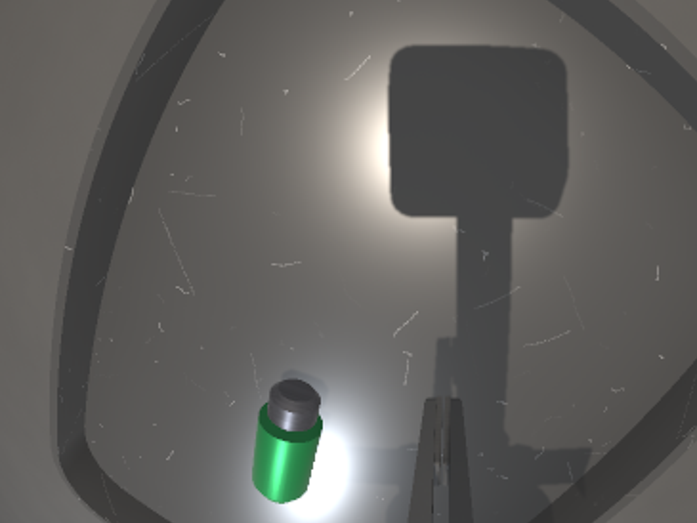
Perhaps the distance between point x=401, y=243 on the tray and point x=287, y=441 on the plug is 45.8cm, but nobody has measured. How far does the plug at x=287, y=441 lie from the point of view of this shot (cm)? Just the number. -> 13.6
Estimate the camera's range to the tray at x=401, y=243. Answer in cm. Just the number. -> 13.4
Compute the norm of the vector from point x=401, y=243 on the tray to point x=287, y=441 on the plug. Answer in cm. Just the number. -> 7.8
